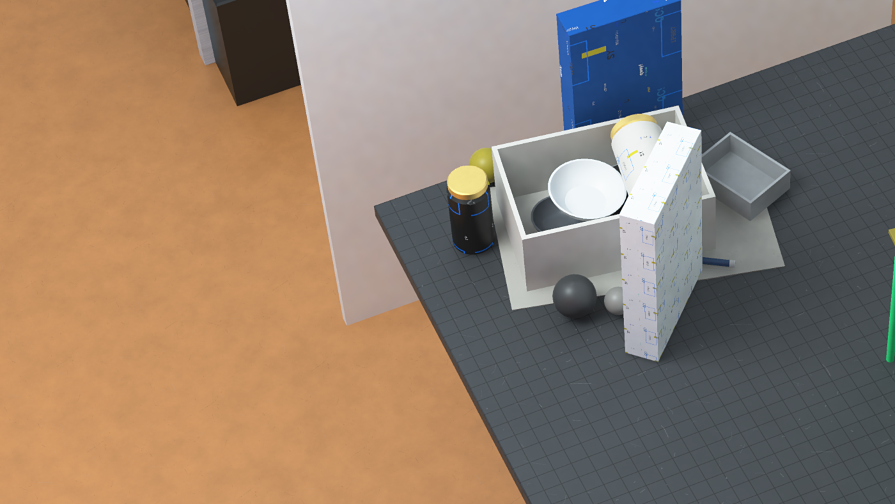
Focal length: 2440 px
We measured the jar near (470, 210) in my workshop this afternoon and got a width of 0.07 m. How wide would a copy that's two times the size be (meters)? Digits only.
0.14
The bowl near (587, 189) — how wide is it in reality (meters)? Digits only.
0.12
